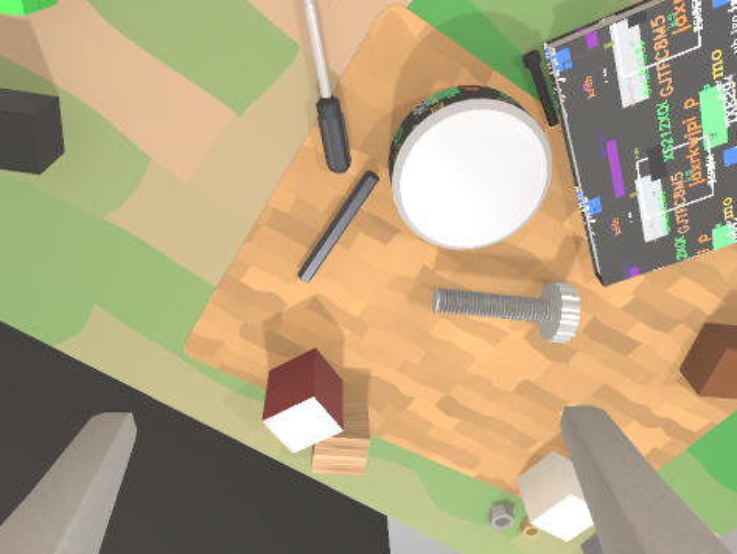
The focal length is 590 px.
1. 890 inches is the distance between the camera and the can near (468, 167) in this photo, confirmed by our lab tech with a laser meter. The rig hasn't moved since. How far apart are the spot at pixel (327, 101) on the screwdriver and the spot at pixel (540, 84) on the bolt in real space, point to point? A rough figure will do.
~4 inches
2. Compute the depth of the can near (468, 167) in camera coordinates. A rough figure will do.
Roughly 12 inches. The 890 inches figure must have the wrong number or unit.
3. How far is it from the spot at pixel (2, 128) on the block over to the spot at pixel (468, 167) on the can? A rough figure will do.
~9 inches
